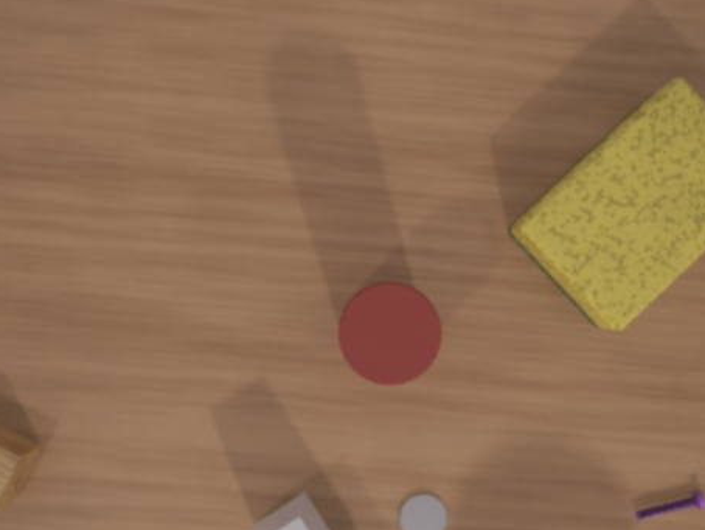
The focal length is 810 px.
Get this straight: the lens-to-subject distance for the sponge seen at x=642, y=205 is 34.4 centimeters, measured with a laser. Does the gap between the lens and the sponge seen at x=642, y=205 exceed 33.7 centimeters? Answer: yes
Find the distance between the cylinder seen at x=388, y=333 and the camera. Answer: 29.7 centimeters
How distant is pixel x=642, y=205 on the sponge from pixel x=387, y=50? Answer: 13.5 centimeters
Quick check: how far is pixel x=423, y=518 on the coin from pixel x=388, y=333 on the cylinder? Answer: 11.5 centimeters
